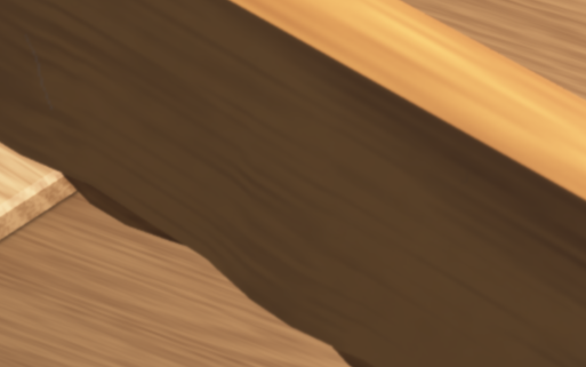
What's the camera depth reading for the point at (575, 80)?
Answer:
Roughly 93.6 cm.
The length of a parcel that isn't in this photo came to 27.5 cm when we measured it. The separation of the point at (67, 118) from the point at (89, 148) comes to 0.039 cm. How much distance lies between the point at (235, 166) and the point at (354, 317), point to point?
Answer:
Roughly 4.1 cm.
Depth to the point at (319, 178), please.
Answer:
Roughly 64.5 cm.
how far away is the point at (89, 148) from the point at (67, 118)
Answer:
I think there's been a mix-up: it looks like 0.8 cm, not 0.039 cm.
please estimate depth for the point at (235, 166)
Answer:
Roughly 66.7 cm.
